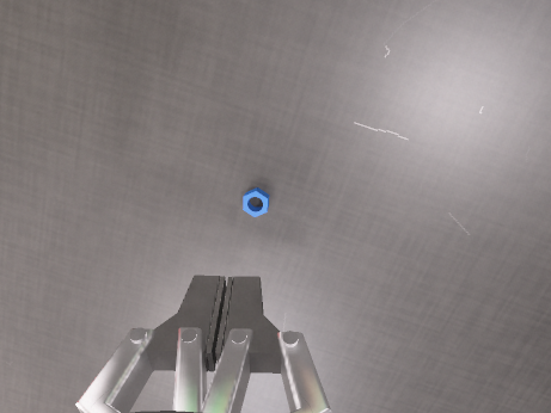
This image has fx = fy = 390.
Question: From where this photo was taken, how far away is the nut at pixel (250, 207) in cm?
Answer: 20.6cm

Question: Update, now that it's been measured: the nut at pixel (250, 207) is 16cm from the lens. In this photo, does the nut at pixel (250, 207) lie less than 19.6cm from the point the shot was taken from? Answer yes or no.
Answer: yes

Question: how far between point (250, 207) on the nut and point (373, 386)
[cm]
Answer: 10.9cm

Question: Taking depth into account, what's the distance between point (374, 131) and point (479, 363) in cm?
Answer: 11.9cm

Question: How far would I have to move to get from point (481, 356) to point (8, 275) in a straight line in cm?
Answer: 22.5cm

